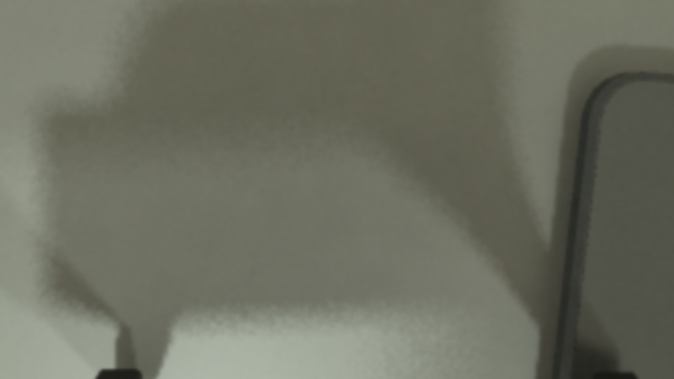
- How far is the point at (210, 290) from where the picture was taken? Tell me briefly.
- Approximately 161 millimetres.
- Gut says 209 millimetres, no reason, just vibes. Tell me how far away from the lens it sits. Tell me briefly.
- Maybe 161 millimetres.
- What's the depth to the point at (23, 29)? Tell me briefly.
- It's about 152 millimetres away.
